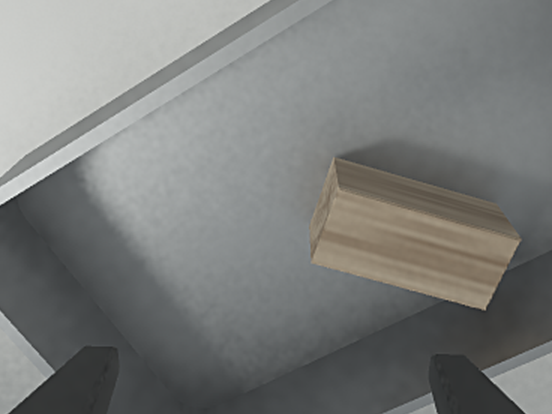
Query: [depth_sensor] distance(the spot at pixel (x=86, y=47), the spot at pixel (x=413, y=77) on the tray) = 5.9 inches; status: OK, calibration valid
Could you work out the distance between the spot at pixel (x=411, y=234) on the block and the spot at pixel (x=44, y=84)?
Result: about 7.2 inches
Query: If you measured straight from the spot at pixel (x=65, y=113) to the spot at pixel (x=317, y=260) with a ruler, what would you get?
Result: about 5.5 inches
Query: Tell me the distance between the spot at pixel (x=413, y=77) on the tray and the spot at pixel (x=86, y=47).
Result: 5.9 inches
